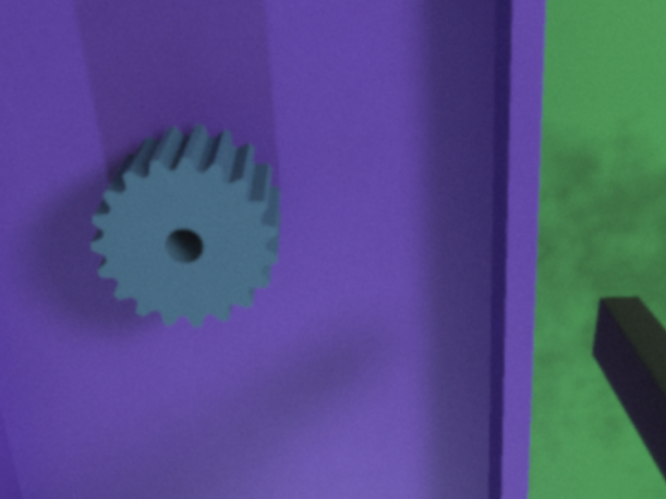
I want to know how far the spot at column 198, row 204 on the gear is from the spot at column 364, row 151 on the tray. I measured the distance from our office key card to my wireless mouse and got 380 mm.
Around 31 mm.
